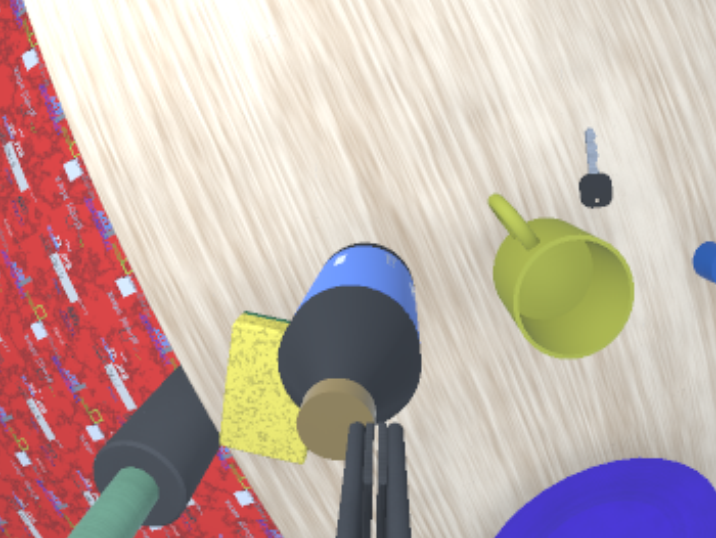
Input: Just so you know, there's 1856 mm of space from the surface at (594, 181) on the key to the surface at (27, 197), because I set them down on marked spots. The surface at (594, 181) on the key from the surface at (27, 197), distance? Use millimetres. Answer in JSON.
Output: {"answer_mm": 1856}
